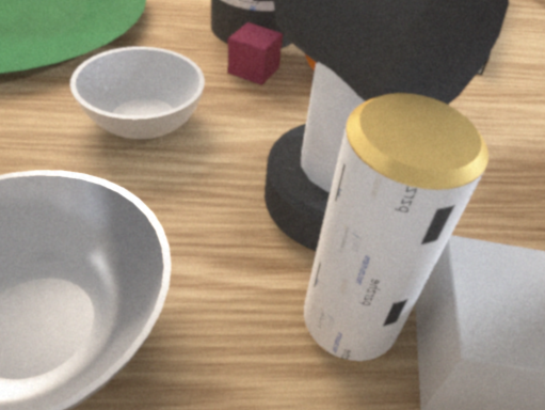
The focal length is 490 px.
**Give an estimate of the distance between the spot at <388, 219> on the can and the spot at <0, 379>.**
19.2 centimetres

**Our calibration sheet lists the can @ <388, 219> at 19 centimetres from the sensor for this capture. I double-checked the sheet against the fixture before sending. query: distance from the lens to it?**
19 centimetres

